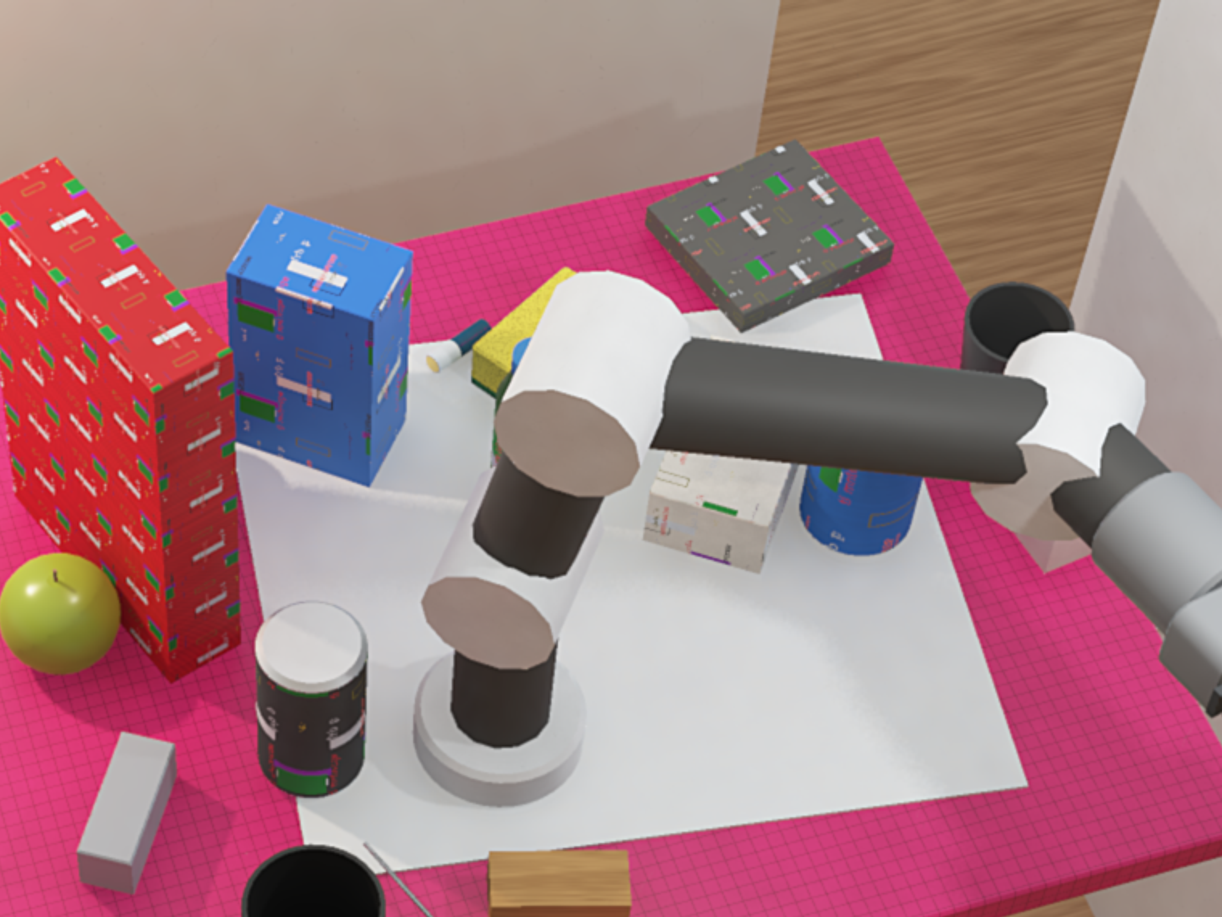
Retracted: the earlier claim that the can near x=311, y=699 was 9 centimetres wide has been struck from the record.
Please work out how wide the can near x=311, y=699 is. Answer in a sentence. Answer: My estimate is 6 centimetres.
